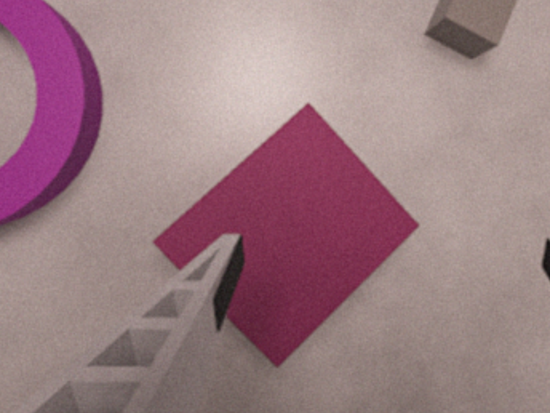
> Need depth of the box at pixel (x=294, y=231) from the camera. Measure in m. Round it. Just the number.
0.2
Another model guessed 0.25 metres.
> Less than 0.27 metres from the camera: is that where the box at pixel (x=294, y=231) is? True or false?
True.
